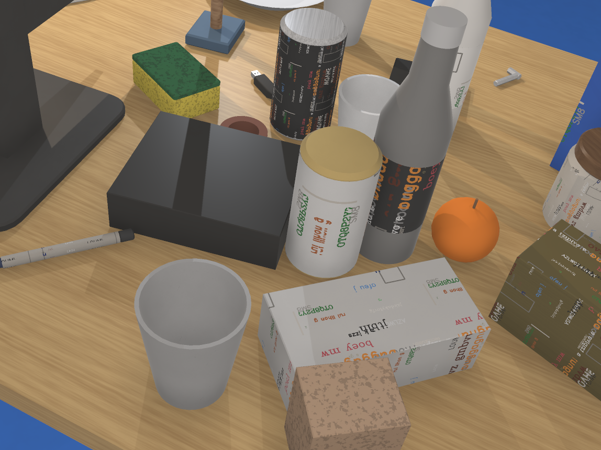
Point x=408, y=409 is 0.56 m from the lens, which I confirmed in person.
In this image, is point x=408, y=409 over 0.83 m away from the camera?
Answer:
No
